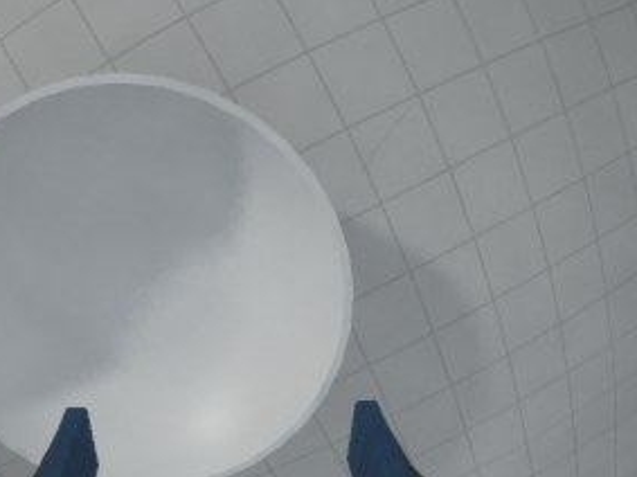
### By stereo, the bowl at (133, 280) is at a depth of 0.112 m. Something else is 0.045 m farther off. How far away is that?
0.157 m

